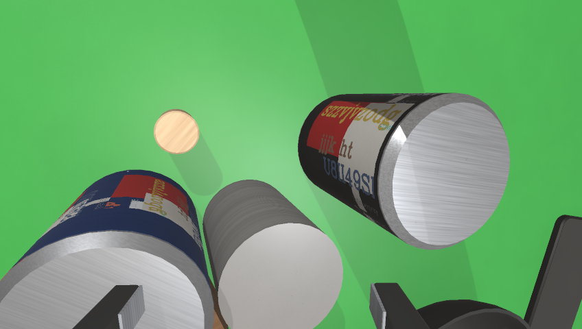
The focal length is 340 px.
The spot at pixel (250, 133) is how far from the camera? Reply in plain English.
Along the camera's viewing axis, the spot at pixel (250, 133) is 23 cm out.

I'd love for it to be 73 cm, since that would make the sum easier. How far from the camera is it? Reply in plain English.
The range from the camera to the spot at pixel (250, 133) is 23 cm.

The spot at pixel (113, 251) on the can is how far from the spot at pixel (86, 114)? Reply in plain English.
Measured point to point, the spot at pixel (113, 251) on the can and the spot at pixel (86, 114) are 12 cm apart.

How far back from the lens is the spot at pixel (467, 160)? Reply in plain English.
The depth at the spot at pixel (467, 160) is 15.3 cm.

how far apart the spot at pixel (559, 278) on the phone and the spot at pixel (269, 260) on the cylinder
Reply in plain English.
Measured point to point, the spot at pixel (559, 278) on the phone and the spot at pixel (269, 260) on the cylinder are 36.6 cm apart.

